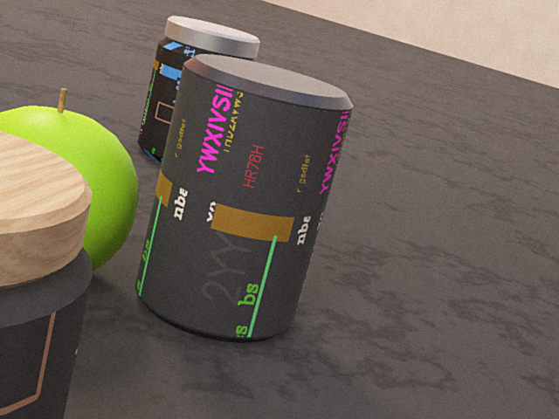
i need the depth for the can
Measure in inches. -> 13
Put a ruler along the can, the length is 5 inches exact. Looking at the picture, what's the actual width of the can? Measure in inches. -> 3
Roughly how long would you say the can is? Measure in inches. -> 5
